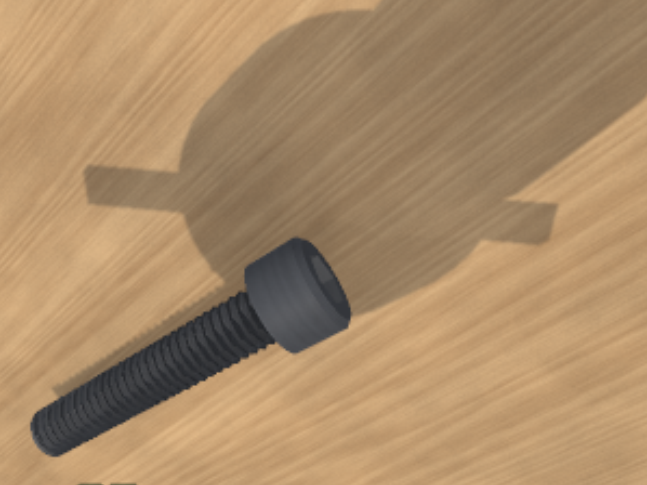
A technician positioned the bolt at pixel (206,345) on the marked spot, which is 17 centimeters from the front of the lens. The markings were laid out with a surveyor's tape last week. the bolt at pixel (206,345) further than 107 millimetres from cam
yes
